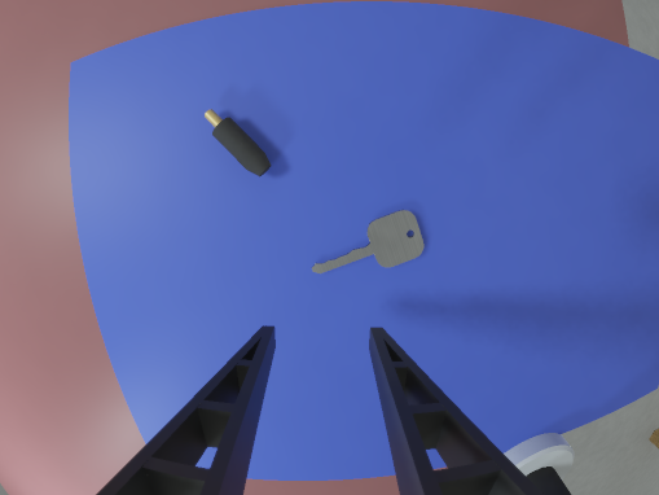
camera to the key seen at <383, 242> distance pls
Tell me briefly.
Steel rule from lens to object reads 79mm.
That's given as 79mm.
